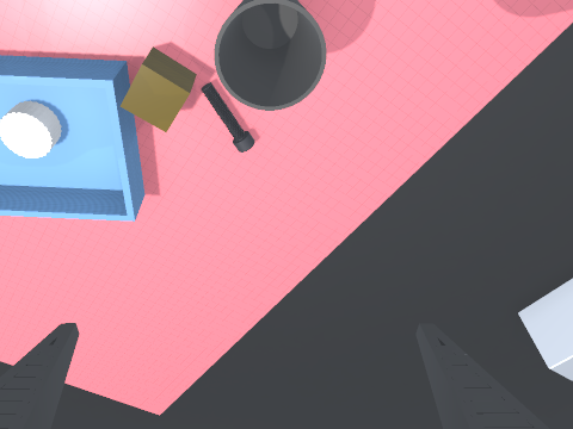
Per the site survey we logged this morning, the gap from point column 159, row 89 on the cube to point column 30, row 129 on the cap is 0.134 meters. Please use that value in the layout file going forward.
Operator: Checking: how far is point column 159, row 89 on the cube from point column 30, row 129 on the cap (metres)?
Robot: 0.134 meters
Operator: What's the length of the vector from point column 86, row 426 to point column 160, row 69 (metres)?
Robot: 2.437 meters
